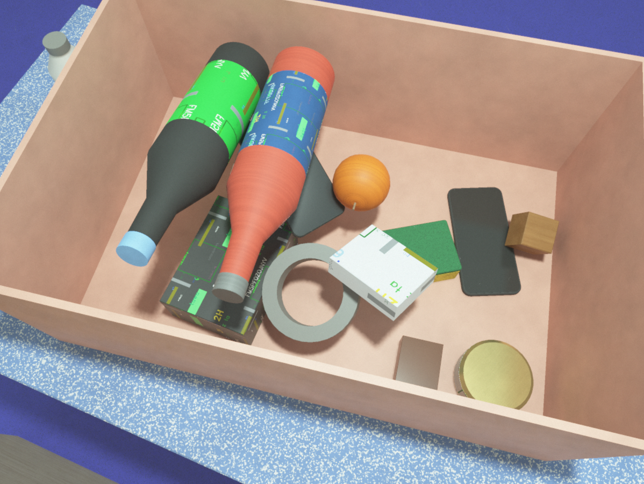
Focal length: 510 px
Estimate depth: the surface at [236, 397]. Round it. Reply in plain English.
The z-distance from the camera to the surface at [236, 397] is 62 centimeters.
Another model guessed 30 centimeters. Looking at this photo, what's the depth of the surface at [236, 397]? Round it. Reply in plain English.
The surface at [236, 397] is at a depth of 62 centimeters.
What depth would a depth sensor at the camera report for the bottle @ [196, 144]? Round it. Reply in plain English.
The camera is separated from the bottle @ [196, 144] by 51 centimeters.
